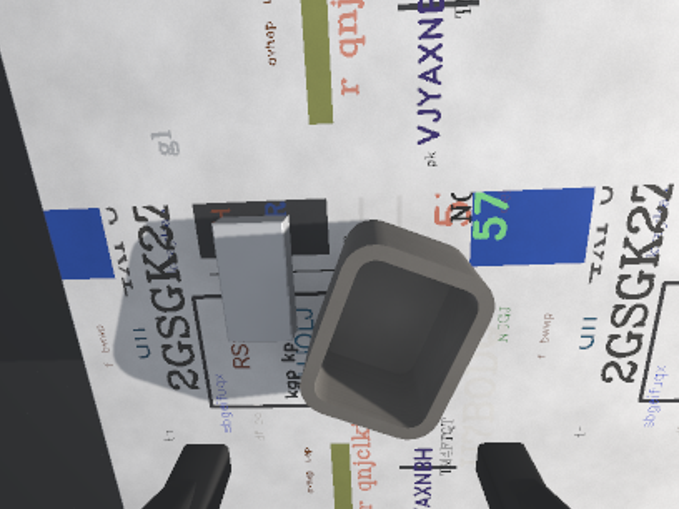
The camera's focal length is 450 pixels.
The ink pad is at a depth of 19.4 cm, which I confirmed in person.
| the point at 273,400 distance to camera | 28.4 cm |
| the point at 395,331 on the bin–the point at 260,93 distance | 14.8 cm |
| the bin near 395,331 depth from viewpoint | 26.4 cm |
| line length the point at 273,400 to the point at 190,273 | 9.5 cm |
